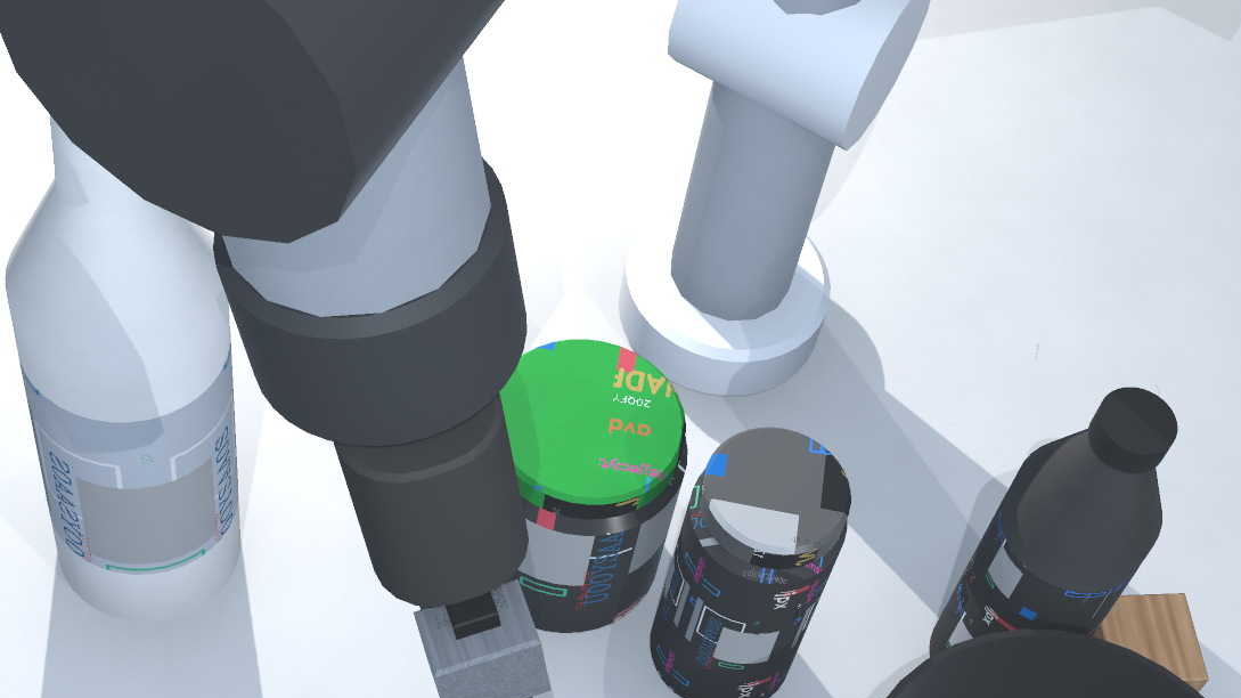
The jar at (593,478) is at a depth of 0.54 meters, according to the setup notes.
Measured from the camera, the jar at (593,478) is 0.54 meters away.
